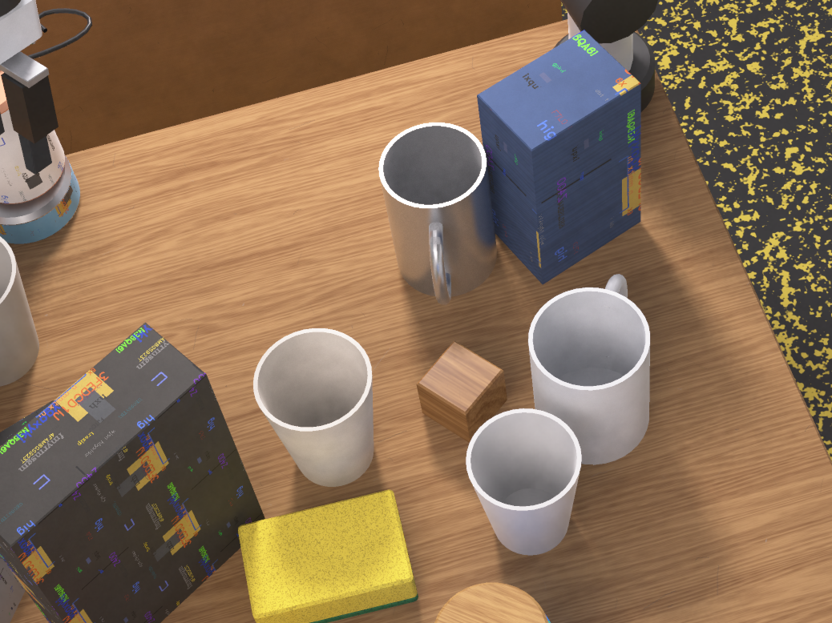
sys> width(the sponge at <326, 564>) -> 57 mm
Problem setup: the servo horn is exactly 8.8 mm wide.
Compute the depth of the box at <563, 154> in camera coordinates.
880 mm
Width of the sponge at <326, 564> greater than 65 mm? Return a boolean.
False
